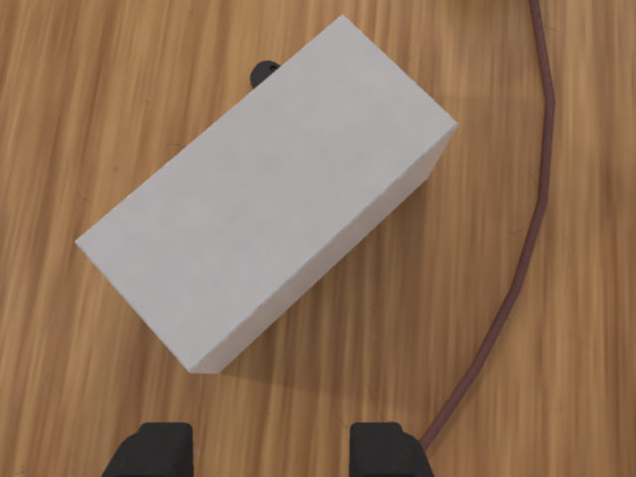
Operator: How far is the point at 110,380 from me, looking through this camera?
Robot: 29 cm
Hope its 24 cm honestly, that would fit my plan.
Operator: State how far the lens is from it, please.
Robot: 29 cm
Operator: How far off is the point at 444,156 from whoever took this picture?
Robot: 31.6 cm
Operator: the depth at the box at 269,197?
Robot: 23.7 cm
